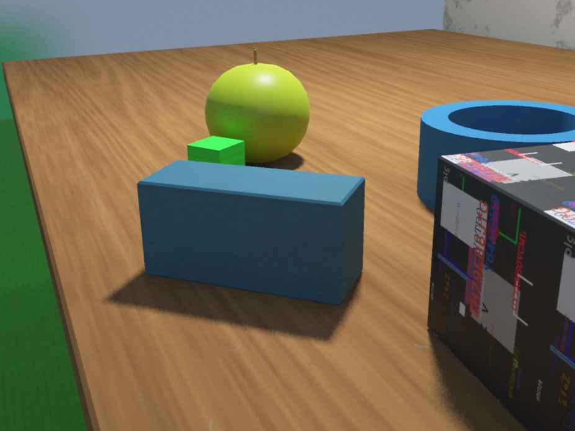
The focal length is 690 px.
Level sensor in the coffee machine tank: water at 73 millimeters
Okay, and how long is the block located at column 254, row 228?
Around 104 millimeters
